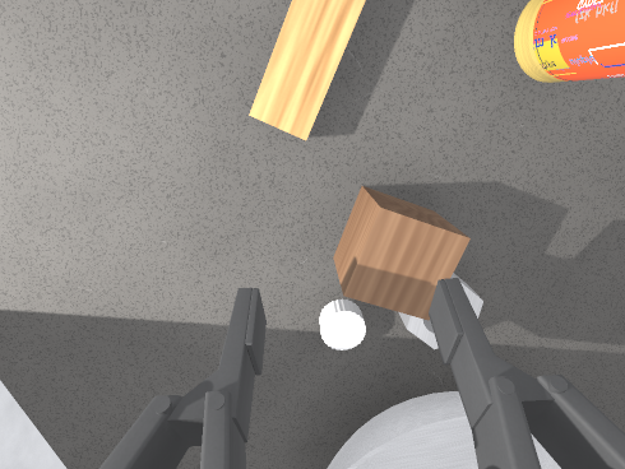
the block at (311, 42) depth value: 15 centimeters
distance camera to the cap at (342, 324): 21 centimeters
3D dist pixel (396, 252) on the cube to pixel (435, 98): 8 centimeters
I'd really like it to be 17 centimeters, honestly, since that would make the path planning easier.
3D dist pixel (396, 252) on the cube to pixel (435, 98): 8 centimeters
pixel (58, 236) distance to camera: 19 centimeters
